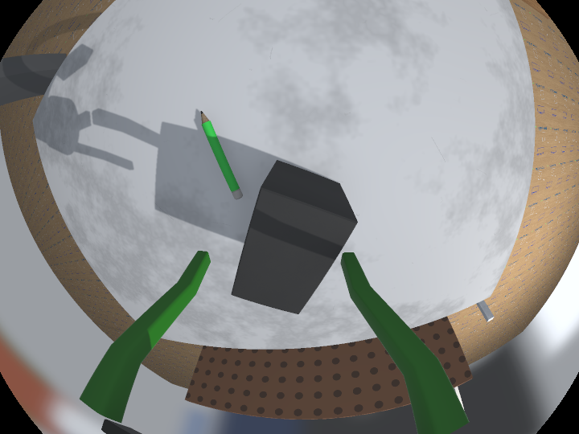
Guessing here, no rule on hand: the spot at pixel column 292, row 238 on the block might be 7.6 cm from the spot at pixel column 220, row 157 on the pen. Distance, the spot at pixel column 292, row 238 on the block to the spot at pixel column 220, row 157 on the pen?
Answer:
I'd say 9.9 cm.
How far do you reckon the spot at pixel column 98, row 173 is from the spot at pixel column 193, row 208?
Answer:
About 16.4 cm apart.
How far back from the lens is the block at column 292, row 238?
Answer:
Looks like 12.2 cm.
